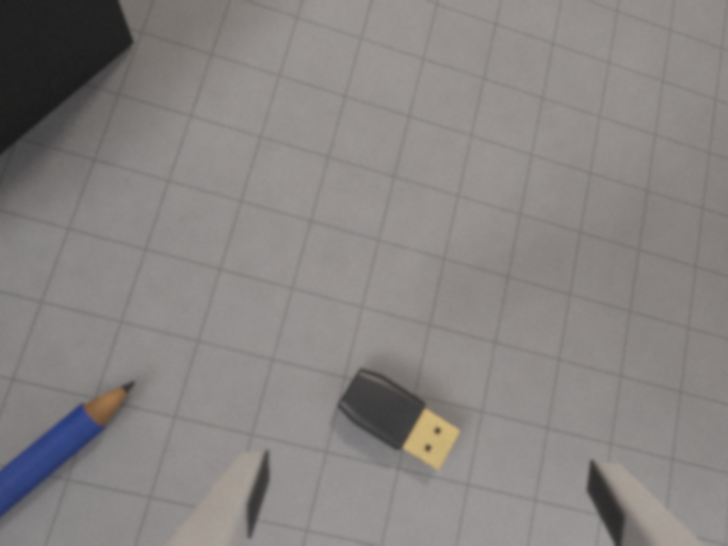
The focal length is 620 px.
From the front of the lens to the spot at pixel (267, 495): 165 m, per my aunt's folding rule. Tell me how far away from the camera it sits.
Roughly 165 millimeters. The 165 m figure must have the wrong number or unit.
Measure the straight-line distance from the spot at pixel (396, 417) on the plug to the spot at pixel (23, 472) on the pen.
approx. 91 millimeters
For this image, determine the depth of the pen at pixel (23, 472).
approx. 149 millimeters
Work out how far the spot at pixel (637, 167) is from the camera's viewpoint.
approx. 202 millimeters
